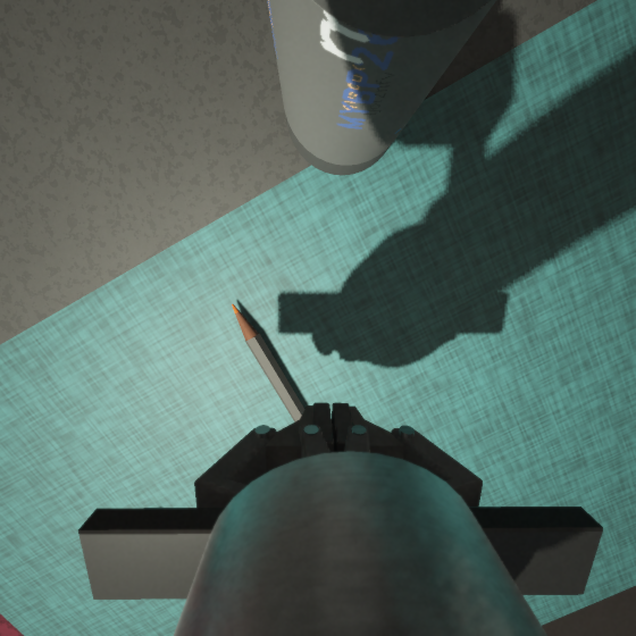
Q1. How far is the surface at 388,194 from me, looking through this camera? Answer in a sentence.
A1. The surface at 388,194 sits about 13.9 centimeters away.

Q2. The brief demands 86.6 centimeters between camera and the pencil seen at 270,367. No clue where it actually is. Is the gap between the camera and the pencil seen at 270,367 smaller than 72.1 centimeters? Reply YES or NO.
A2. YES

